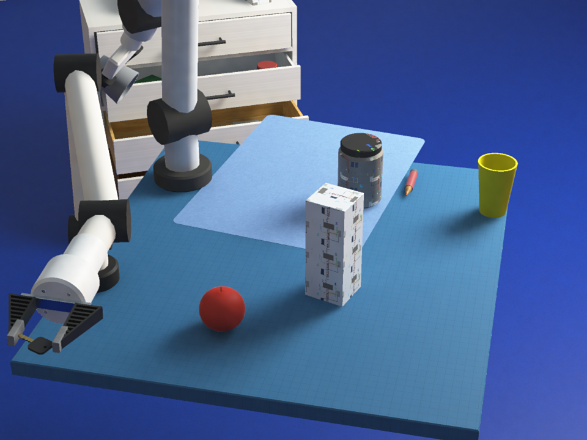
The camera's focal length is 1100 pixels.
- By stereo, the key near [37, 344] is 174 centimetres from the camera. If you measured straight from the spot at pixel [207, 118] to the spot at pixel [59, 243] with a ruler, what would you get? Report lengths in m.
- Roughly 1.79 m
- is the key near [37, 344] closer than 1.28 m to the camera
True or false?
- False
